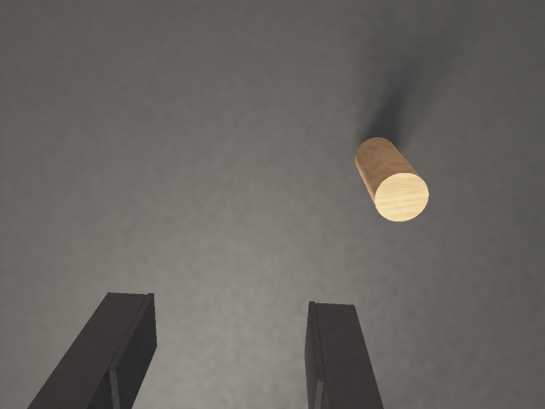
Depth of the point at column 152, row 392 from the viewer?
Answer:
34 centimetres
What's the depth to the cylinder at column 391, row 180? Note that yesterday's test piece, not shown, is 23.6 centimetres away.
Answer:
19.5 centimetres
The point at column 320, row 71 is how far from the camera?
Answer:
23.7 centimetres
